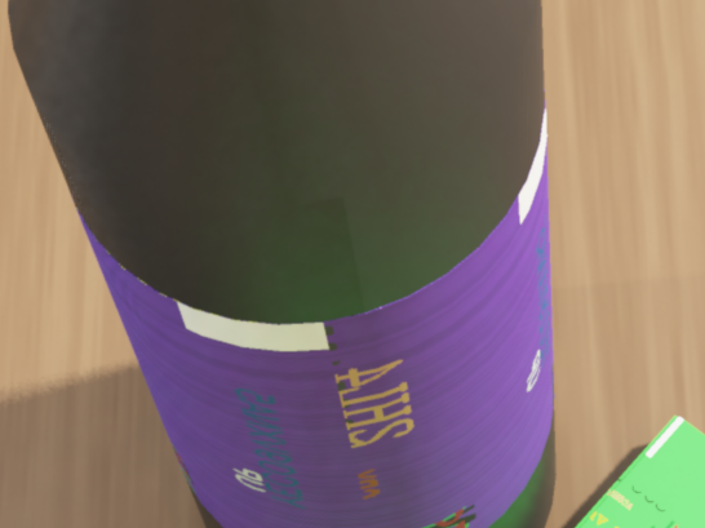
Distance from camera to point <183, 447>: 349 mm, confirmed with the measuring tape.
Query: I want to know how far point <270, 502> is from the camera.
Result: 344 mm
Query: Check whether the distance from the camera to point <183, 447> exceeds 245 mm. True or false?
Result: True
